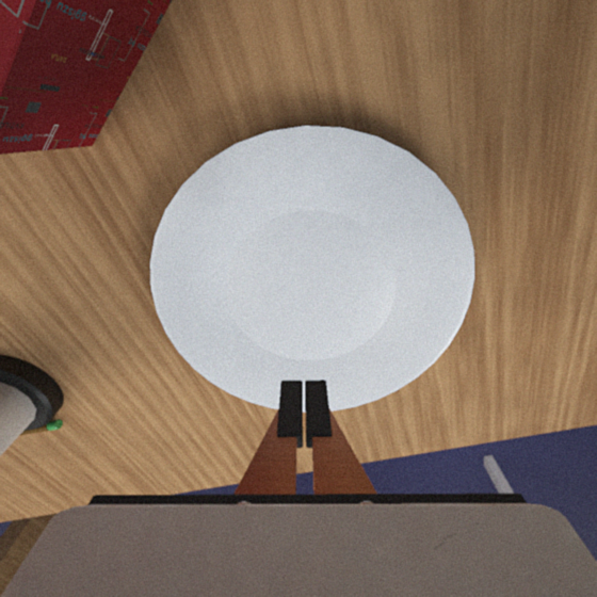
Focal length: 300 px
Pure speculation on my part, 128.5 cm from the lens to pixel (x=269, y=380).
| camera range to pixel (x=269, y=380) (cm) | 28 |
